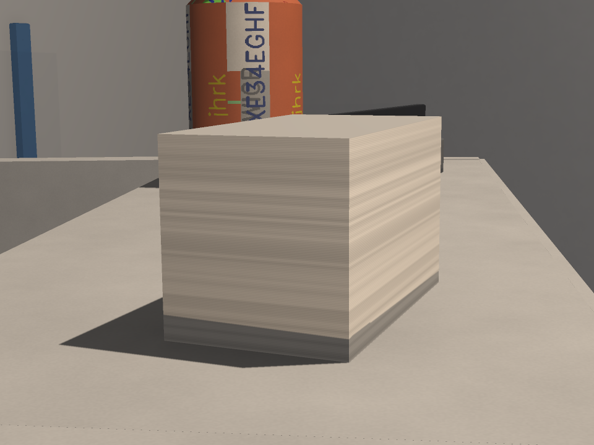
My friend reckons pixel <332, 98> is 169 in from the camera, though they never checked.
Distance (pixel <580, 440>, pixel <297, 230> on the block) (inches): 3
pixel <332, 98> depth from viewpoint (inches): 148
